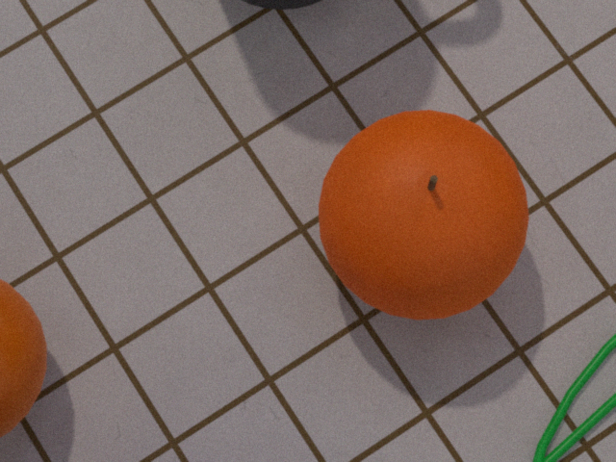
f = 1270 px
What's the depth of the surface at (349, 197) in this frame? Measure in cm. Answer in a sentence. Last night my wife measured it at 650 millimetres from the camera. Relative to the camera, the surface at (349, 197) sits at a depth of 65 centimetres.
